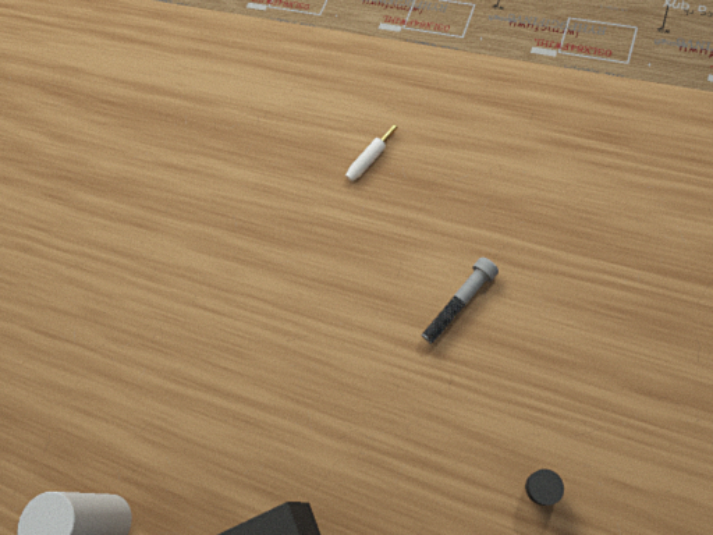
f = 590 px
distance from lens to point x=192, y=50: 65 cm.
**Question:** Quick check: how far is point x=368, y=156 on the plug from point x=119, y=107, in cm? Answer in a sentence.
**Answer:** I get 29 cm.

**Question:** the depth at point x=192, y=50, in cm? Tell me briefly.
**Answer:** 65 cm from the camera.

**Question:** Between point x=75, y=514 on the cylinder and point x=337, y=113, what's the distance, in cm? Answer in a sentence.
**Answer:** I get 41 cm.

